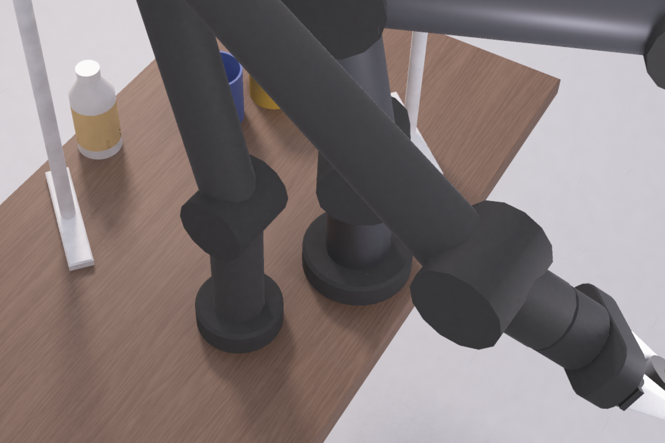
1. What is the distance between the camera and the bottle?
about 1.4 m
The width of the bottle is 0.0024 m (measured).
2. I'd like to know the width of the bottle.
I think there's been a mix-up: it looks like 0.06 m, not 0.0024 m.
